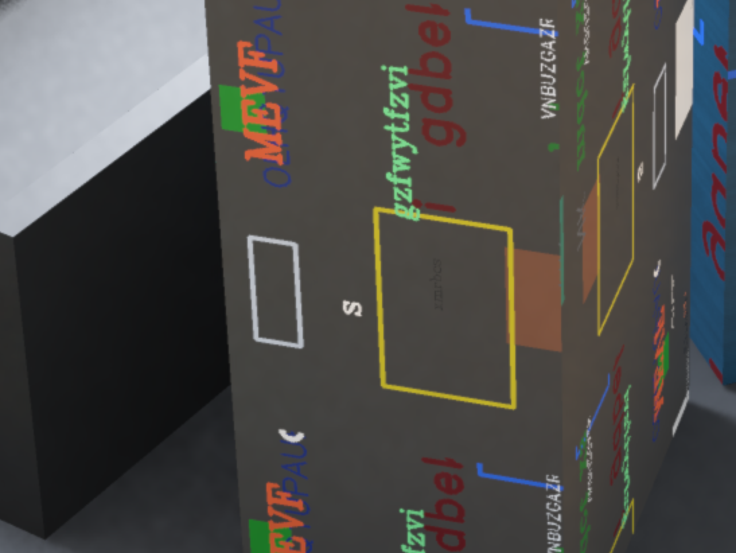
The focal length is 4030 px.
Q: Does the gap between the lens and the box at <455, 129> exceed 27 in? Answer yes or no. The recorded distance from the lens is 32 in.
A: Yes.
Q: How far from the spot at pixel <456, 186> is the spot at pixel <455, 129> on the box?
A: Roughly 0.5 in.
